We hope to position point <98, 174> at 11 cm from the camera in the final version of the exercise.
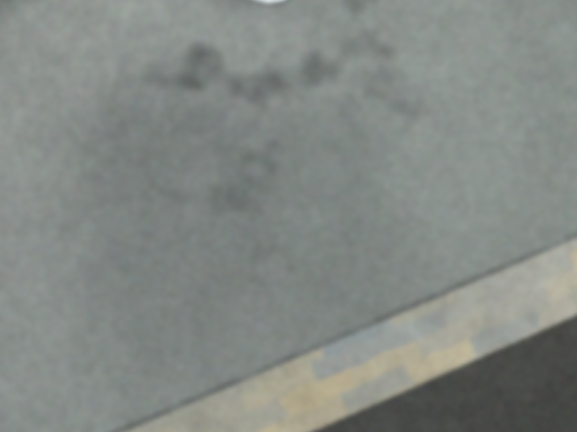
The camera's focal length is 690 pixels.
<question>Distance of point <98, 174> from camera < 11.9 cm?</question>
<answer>no</answer>
